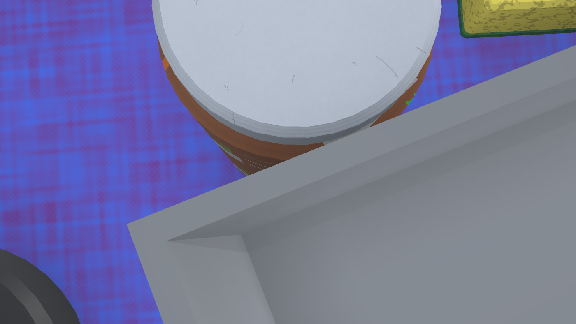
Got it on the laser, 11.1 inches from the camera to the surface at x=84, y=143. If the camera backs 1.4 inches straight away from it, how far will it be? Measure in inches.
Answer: 12.5
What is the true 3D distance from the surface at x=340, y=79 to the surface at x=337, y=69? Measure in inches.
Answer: 0.1
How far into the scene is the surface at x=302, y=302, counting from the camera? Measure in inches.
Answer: 10.7
